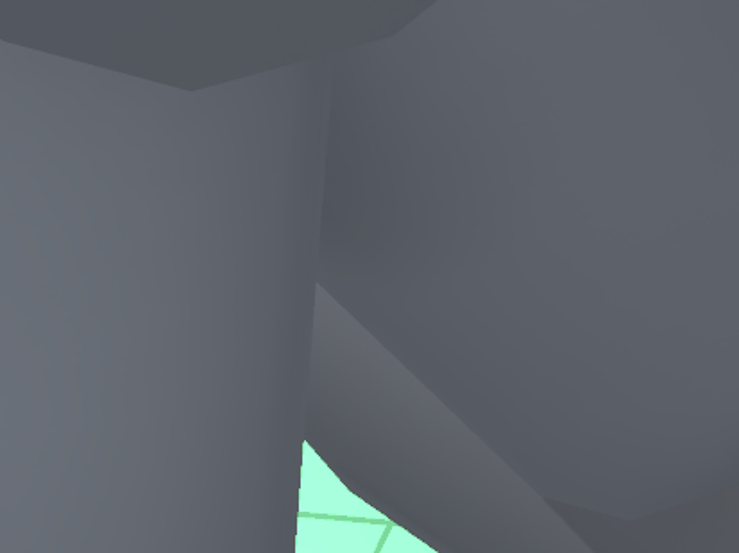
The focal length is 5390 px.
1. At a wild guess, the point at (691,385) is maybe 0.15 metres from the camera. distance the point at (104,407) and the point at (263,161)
It's about 0.026 metres.
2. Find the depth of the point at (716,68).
I'd say 0.551 metres.
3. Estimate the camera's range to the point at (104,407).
The depth is 0.475 metres.
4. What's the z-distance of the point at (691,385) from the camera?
0.596 metres.
